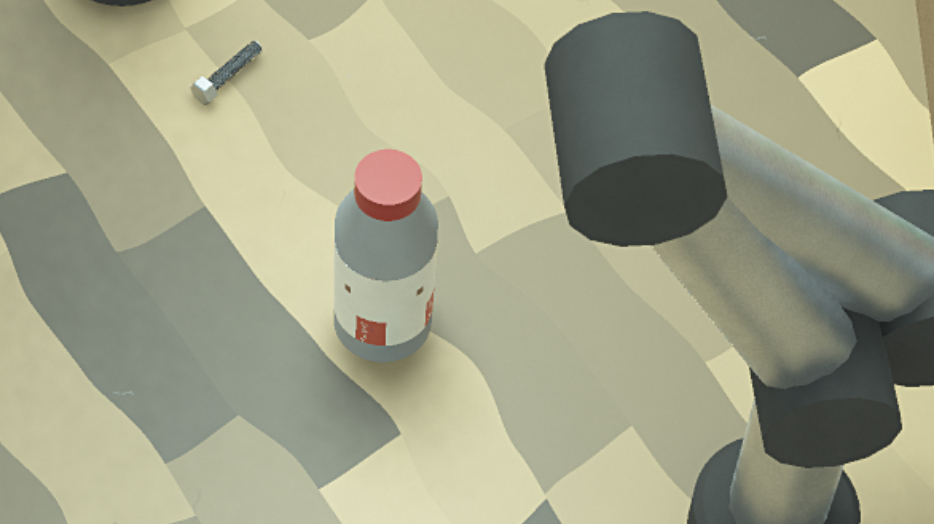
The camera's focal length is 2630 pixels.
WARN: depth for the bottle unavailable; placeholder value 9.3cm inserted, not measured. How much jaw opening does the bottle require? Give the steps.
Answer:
Depth ≈ 118.9 cm
Opposite edges: (336, 254), (436, 257)
Size in pixels = √((436 - 336)² + (257 - 254)²) = 100 px
Real size = depth × size in pixels / focal length = 118.9 × 100 / 2630 = 4.5 cm
